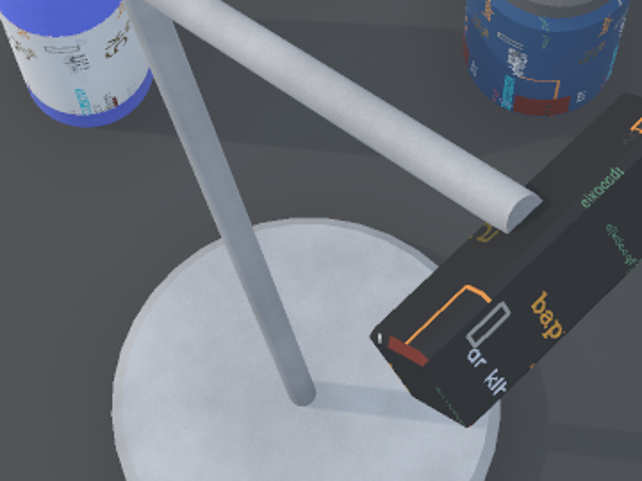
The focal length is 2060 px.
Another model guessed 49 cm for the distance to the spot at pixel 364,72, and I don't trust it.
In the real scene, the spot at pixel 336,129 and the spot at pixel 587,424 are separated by 18 cm, point to point.
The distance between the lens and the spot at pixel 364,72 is 96 cm.
